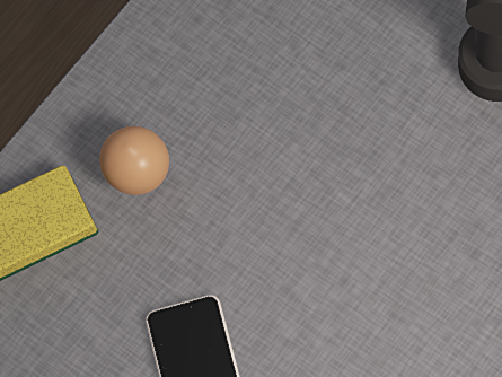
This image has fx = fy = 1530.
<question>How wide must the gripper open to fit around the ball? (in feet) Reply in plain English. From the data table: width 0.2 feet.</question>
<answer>The stated value is 0.2 feet.</answer>
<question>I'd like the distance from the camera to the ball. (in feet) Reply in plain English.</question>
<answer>4.5 feet.</answer>
